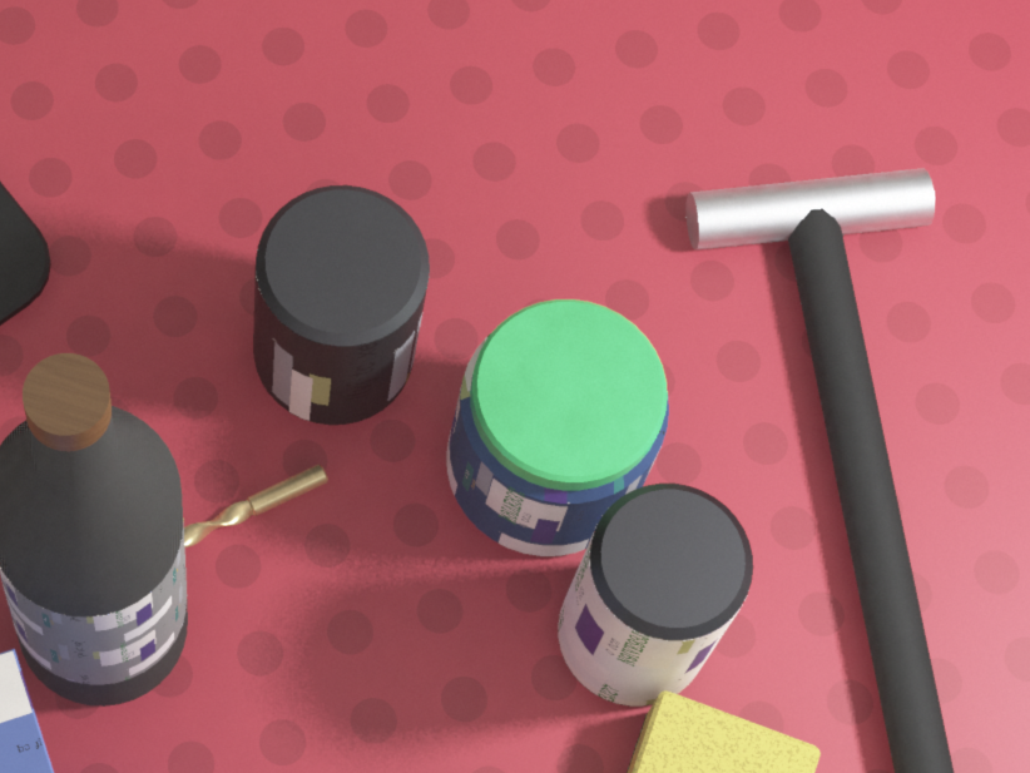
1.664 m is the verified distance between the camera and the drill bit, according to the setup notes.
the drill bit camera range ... 1.664 m
